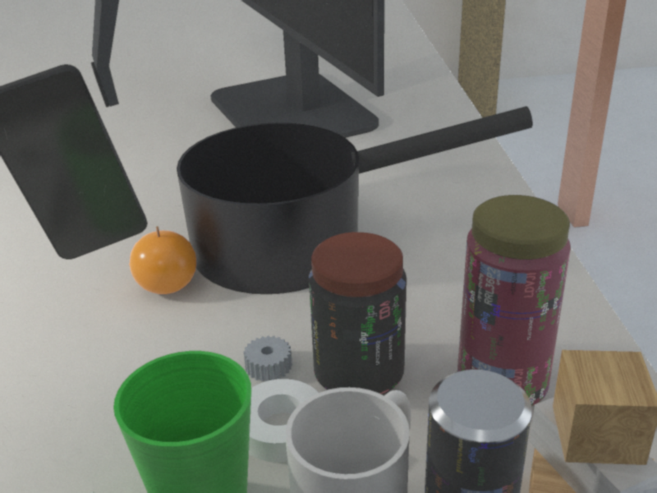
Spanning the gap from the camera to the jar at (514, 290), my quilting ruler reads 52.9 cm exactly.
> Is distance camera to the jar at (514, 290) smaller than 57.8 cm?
Yep.
